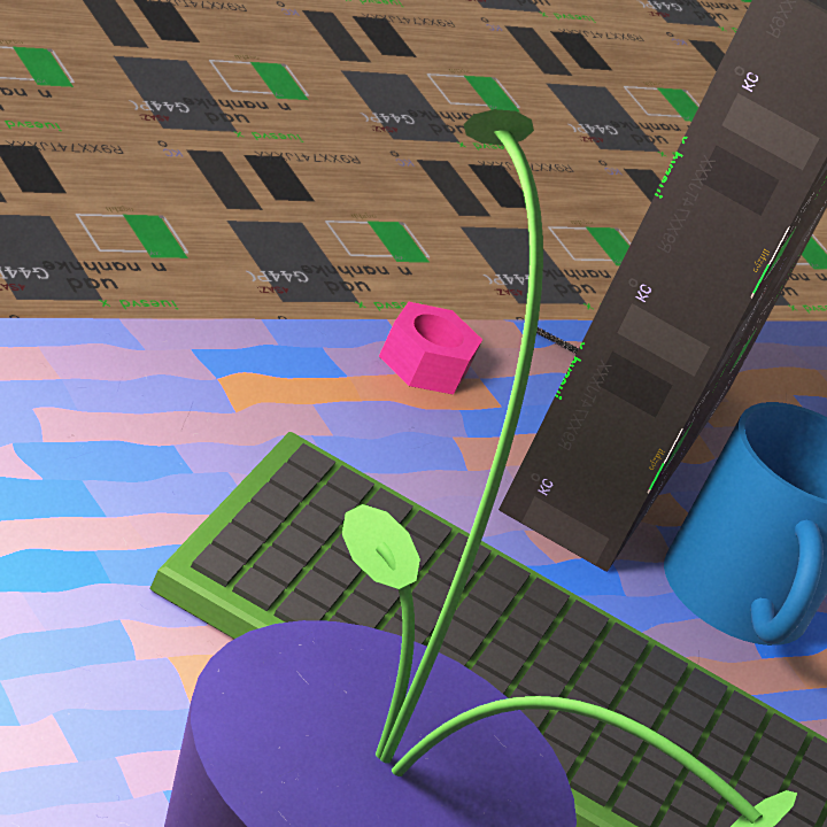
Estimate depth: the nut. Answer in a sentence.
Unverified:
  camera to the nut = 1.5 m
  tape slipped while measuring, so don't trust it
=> I'd say 1.39 m.
